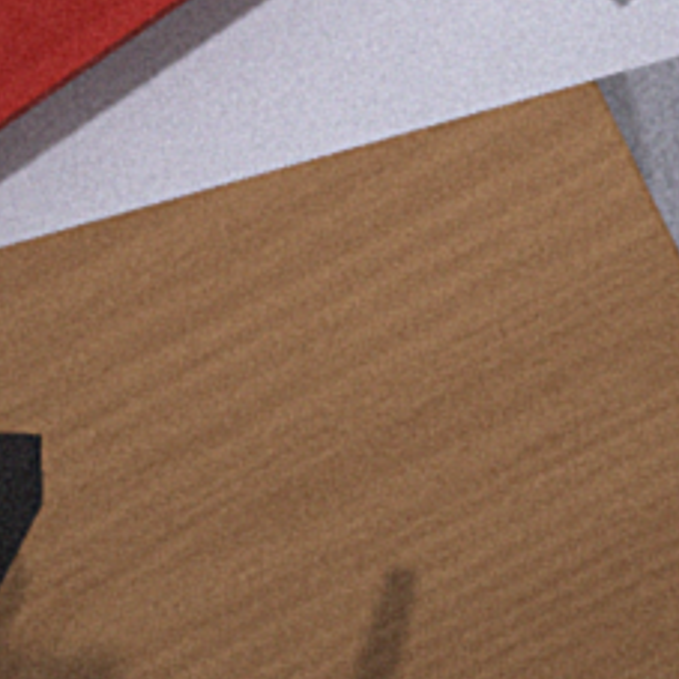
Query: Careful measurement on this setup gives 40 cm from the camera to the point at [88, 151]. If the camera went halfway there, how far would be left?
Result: 20 cm.
